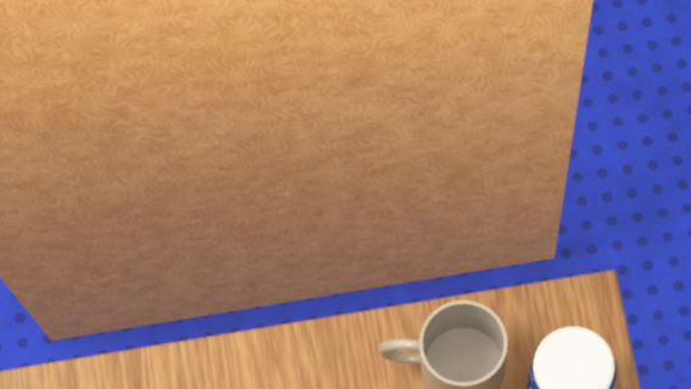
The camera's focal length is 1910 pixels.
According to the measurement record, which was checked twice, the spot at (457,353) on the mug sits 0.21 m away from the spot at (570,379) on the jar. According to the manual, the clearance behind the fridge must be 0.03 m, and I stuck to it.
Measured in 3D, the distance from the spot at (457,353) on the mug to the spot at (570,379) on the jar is 0.21 m.
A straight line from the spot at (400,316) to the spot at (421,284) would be 0.93 m long.
